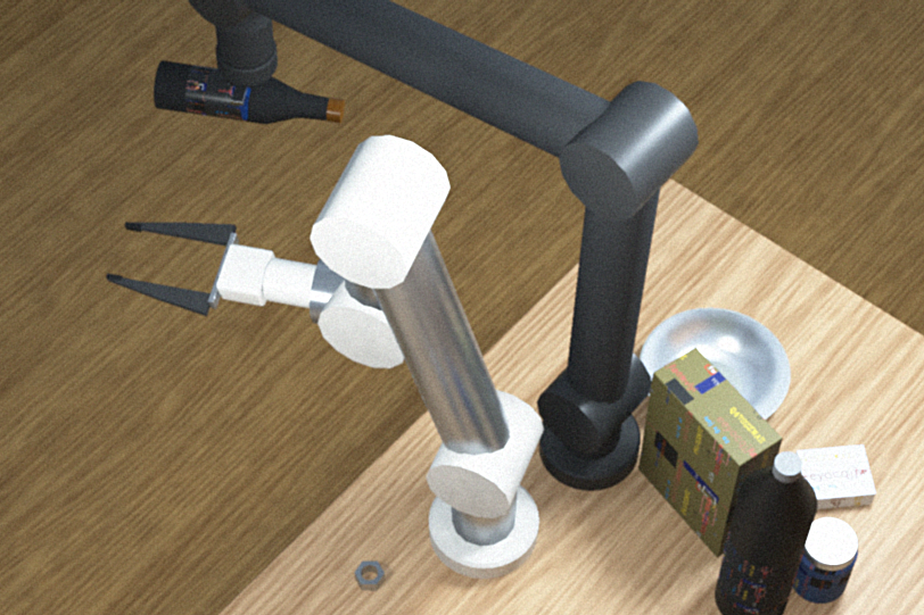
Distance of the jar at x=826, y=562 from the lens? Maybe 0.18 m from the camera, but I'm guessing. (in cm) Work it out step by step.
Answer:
Physical size ≈ 10.9 cm
Endpoints: (814, 603), (841, 520)
Apparent size = √((841 − 814)² + (603 − 520)²) = 87 px
Focal length ≈ 1870 px
Distance = focal length × physical size / apparent size = 1870 × 10.9 / 87 = 234.3 cm
